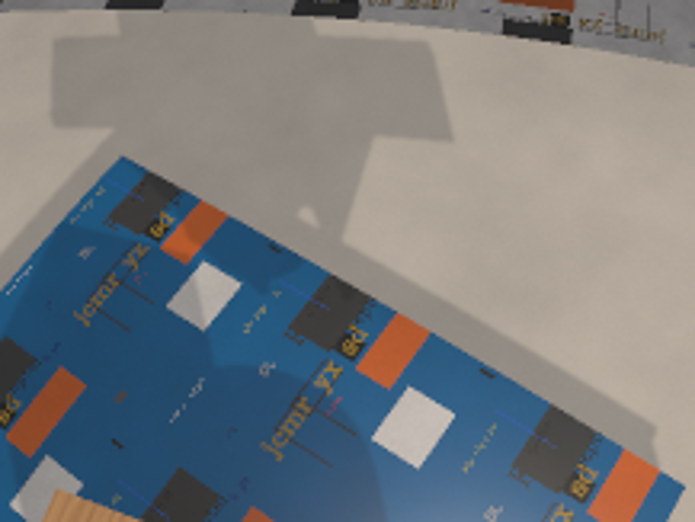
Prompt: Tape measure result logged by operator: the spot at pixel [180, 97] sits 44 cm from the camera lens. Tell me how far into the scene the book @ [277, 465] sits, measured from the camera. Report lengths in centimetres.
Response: 31.8

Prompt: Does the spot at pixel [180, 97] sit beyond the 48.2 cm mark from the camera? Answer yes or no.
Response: No.

